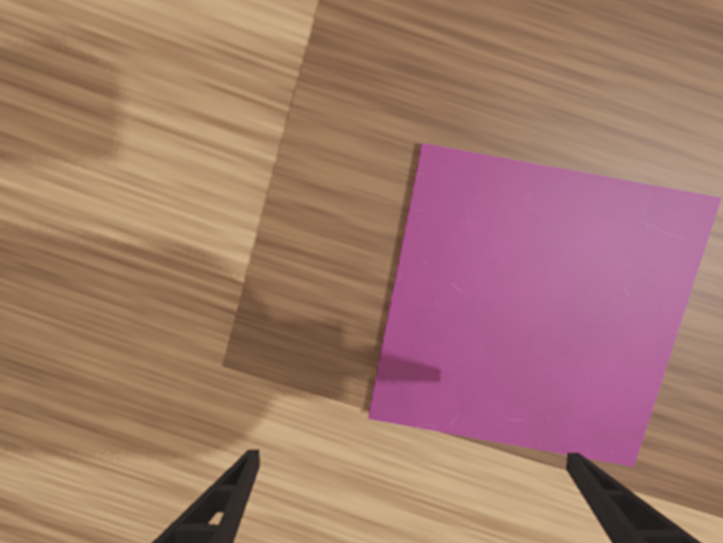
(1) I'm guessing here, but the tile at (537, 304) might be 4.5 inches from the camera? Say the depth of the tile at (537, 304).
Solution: It's 5.4 inches away.
